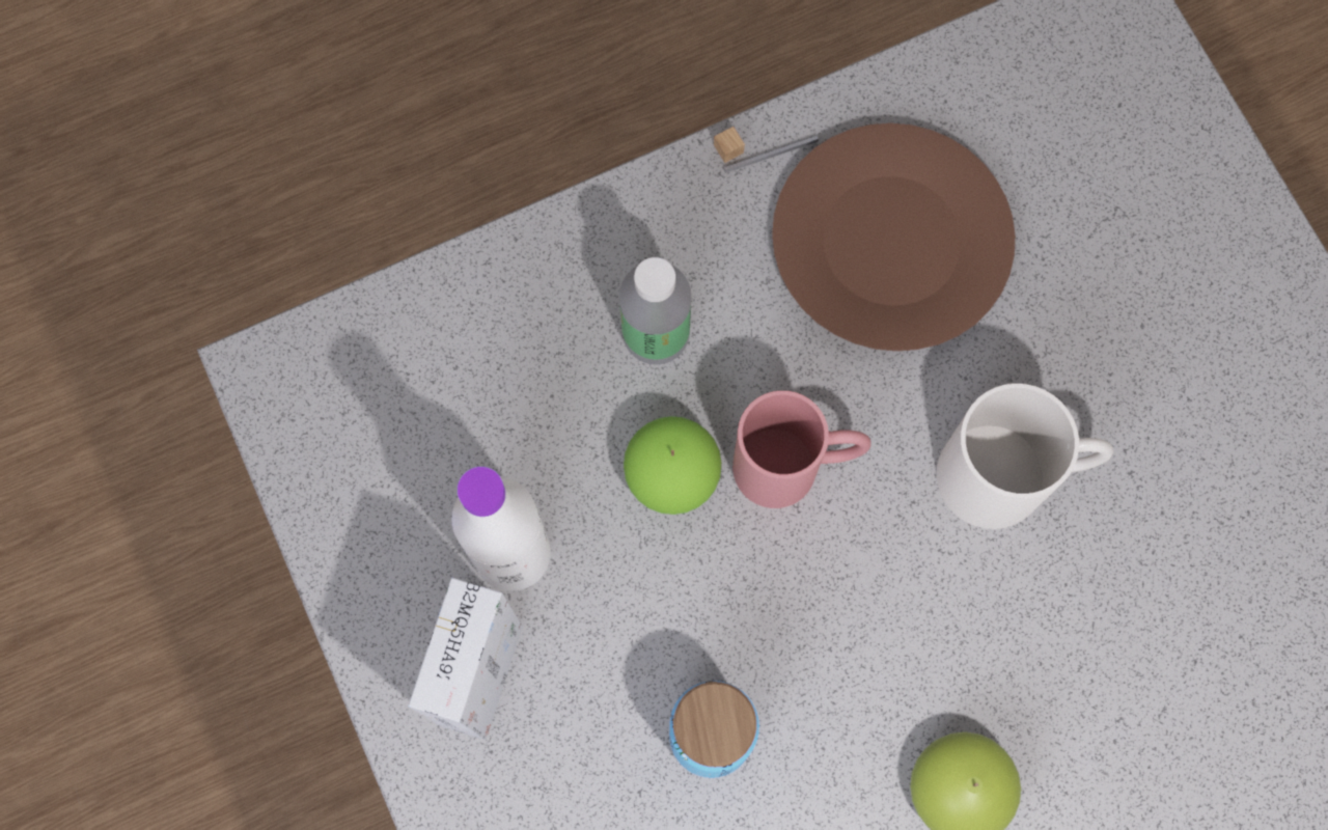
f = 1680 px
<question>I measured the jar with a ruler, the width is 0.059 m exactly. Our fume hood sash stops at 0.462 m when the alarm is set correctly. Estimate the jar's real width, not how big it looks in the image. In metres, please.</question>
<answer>0.059 m</answer>
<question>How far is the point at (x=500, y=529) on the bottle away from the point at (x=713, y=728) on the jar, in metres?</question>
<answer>0.193 m</answer>
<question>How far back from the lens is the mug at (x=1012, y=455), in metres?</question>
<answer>1.269 m</answer>
